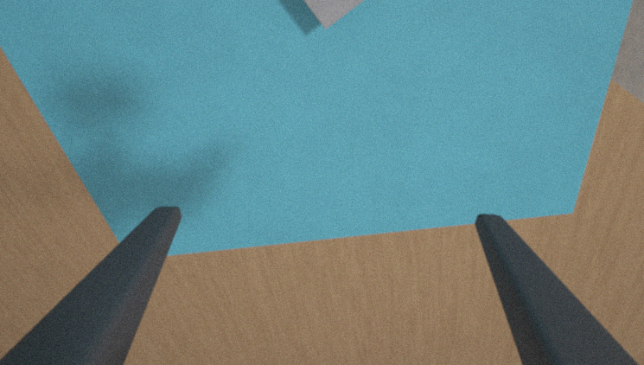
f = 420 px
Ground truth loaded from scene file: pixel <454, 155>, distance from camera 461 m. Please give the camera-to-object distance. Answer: That 461 m doesn't fit this picture. I'd estimate 461 mm.
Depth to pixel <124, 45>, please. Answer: 389 mm.
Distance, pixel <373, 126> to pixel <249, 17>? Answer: 164 mm.
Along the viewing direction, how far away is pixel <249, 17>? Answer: 373 mm.
